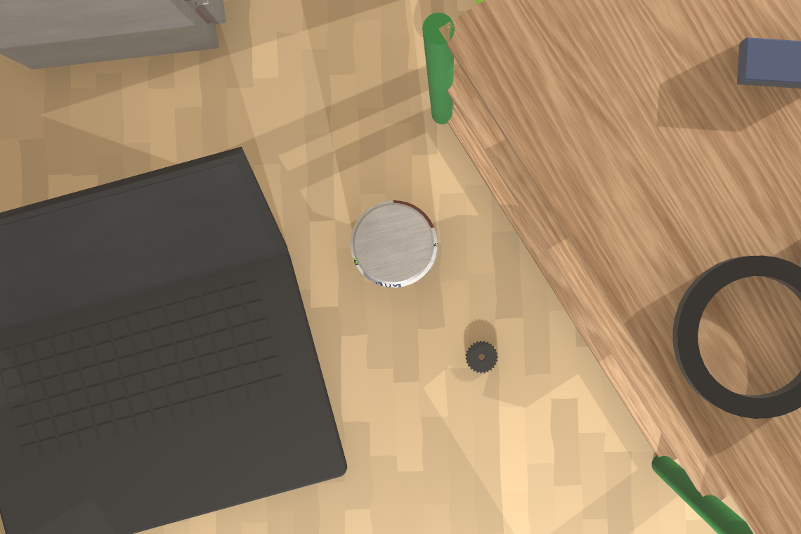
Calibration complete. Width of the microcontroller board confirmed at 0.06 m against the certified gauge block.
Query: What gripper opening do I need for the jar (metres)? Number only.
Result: 0.08
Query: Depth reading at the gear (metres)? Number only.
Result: 1.76
